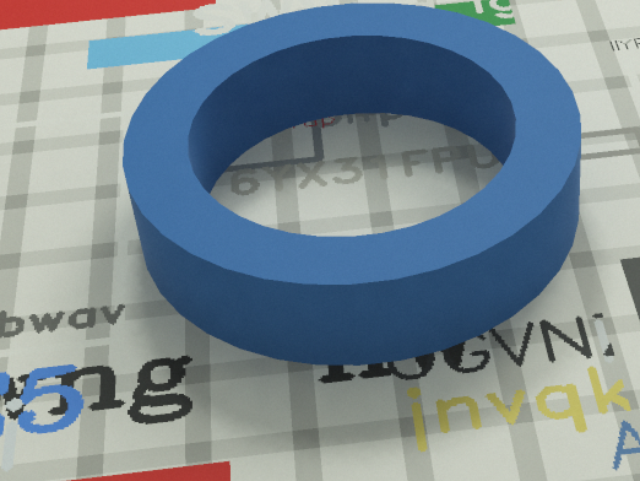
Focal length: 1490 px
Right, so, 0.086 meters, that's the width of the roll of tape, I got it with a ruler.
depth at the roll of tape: 0.262 meters
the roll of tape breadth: 0.086 meters
